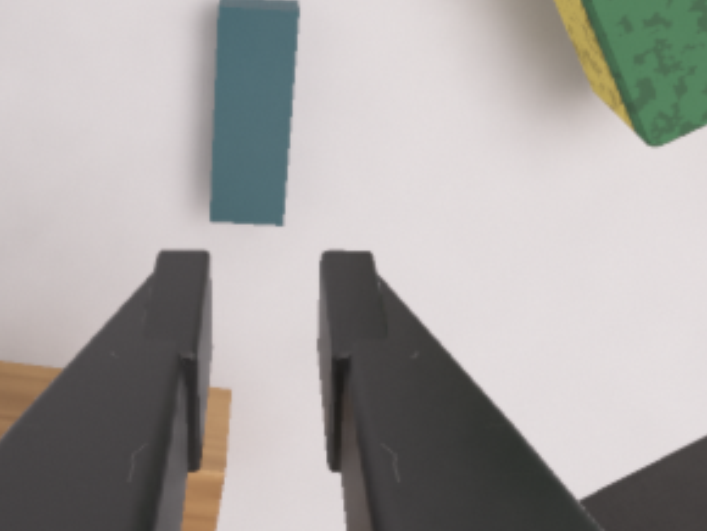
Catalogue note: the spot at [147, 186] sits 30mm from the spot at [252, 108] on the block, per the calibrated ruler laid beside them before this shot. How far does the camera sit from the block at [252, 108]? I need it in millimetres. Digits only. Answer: 163
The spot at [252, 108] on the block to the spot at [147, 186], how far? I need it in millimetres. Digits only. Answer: 30
